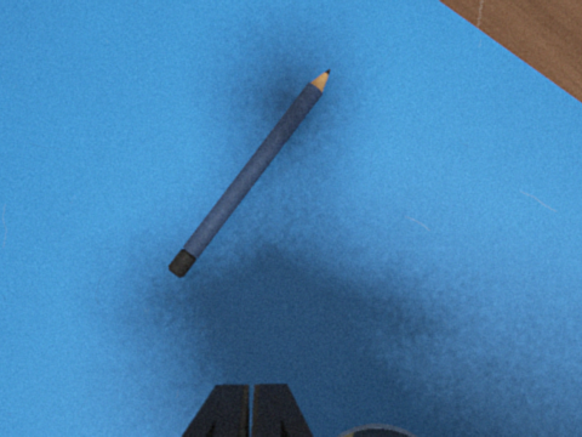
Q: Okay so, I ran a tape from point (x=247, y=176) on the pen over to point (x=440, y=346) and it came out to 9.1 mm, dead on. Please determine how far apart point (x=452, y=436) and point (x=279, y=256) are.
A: 8.6cm.
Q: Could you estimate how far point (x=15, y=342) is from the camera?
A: 25.6cm.
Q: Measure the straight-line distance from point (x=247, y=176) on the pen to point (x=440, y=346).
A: I think there's been a mix-up: it looks like 9.1cm, not 9.1 mm.
